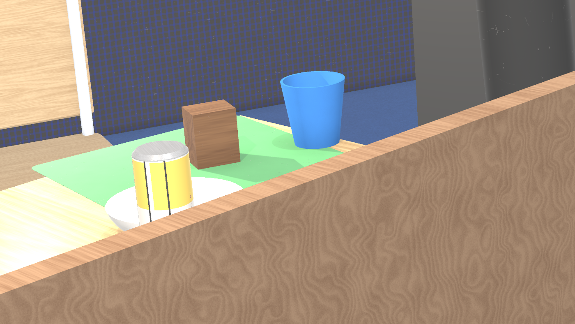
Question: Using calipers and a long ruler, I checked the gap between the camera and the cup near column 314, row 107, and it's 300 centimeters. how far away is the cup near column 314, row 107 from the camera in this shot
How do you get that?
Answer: Depth ≈ 300.0 cm (from the question)
Answer: 300.0 cm
